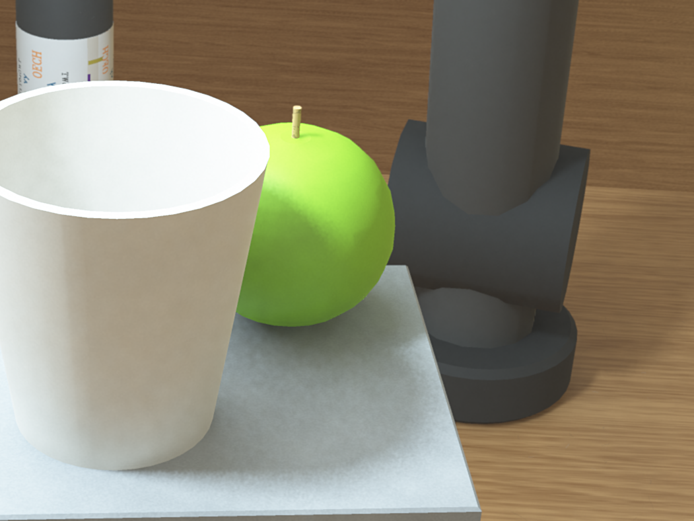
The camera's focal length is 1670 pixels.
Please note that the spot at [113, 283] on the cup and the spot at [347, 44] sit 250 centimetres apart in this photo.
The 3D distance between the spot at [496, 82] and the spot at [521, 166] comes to 5.5 centimetres.
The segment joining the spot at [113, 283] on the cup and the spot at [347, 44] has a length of 250 centimetres.
